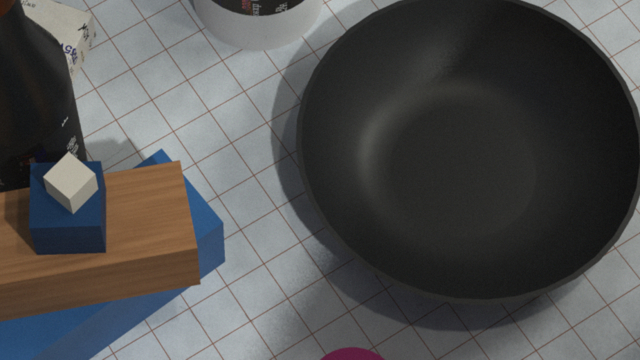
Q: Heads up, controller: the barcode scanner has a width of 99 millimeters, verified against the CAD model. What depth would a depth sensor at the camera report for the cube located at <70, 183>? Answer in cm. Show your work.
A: Actual size: about 2.2 cm
Opposite edges: (54, 165), (87, 199)
Size in the image = sqrt((87 - 54)^2 + (199 - 165)^2) = 47 px
Focal length: about 1760 px
Depth = focal length * actual size / size in the image = 1760 * 2.2 / 47 = 82.4 cm
